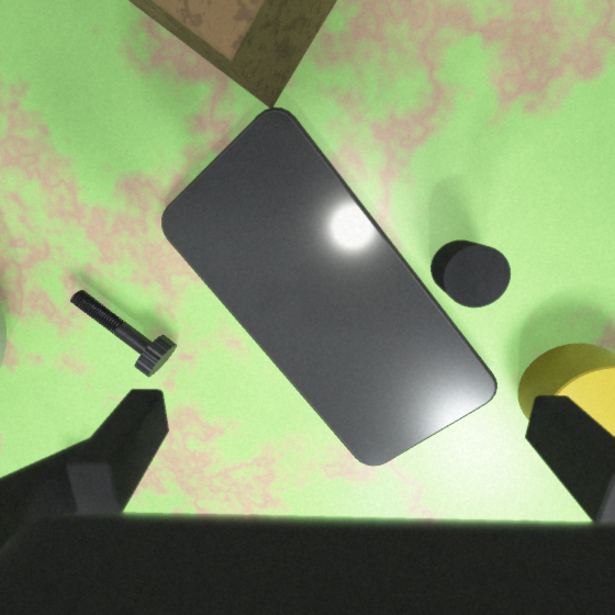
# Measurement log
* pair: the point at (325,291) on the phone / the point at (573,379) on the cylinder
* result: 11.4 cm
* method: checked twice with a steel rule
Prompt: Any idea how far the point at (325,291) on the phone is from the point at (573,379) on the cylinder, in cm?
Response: 11.4

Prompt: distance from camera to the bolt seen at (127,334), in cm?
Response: 19.3

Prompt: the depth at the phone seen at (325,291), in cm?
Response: 17.8

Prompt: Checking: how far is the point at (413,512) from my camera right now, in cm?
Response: 21.5

